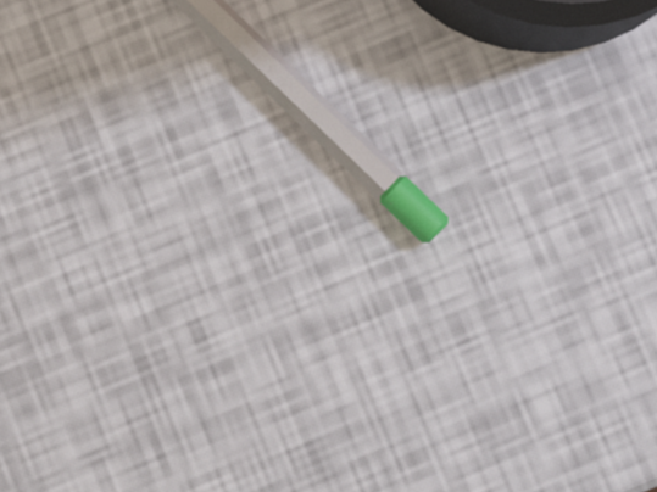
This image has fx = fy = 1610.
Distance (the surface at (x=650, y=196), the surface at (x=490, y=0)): 0.063 metres
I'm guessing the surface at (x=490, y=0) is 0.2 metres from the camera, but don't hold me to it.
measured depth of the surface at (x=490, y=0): 0.326 metres
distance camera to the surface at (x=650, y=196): 0.358 metres
